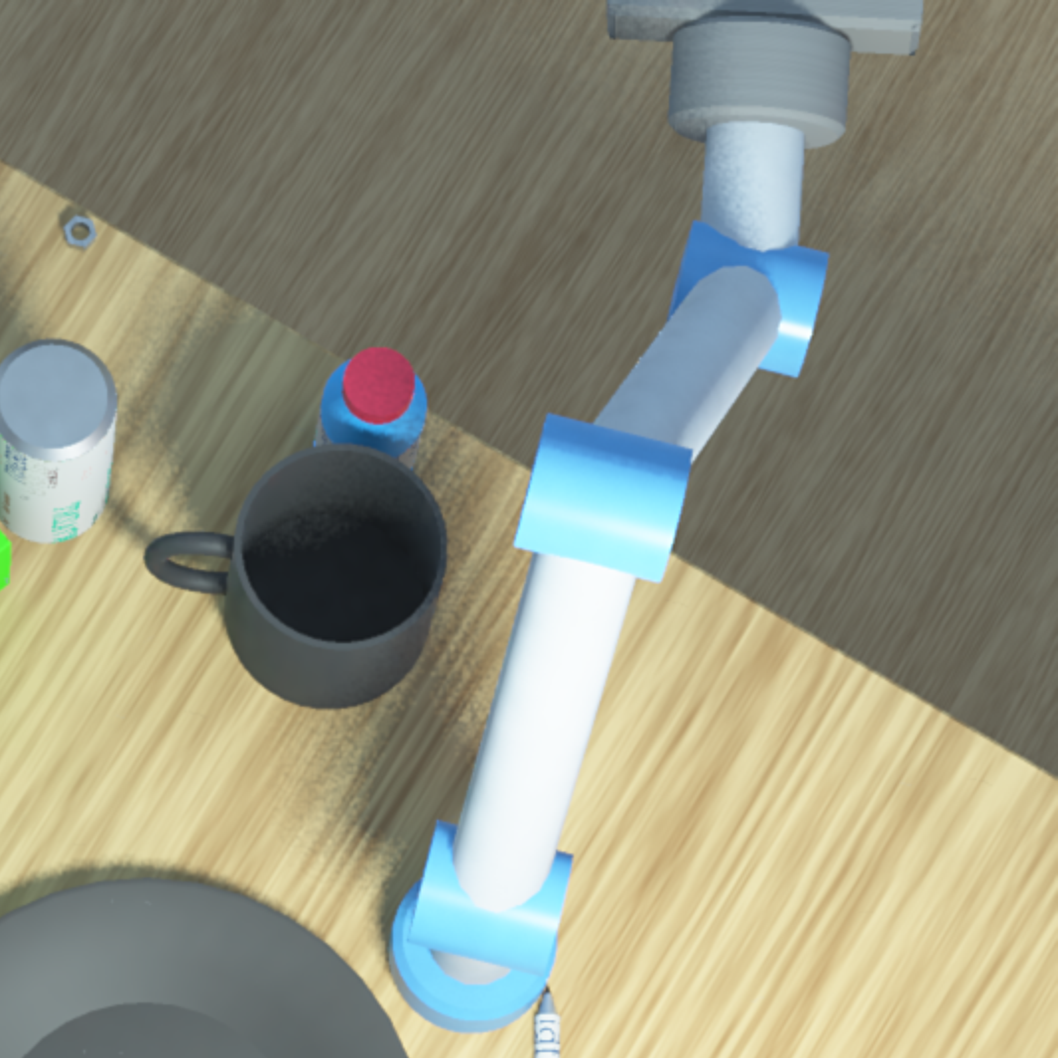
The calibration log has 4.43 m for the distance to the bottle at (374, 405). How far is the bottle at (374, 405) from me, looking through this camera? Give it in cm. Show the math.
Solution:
Distance = 443.0 cm (as stated)
No estimate is needed, so the answer is 443.0 cm.
